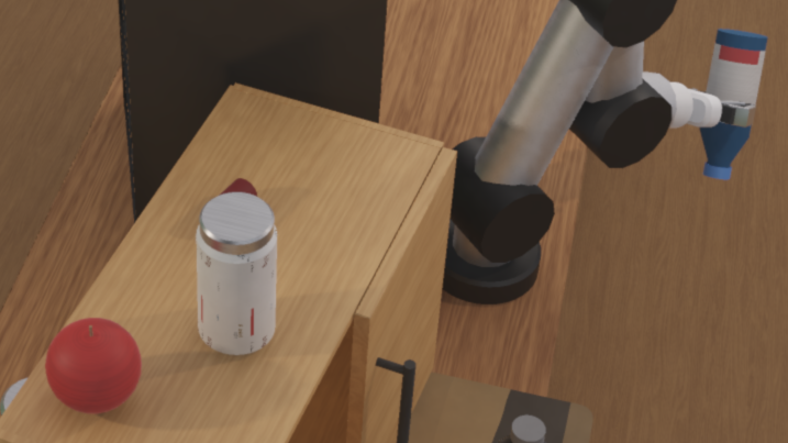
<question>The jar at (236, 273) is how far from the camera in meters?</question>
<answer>Maybe 1.39 m.</answer>
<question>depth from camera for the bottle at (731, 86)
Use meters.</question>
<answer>Its depth is about 1.98 m.</answer>
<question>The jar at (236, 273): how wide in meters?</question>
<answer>Approximately 0.06 m.</answer>
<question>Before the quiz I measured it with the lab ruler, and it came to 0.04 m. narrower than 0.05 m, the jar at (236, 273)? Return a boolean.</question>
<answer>true</answer>
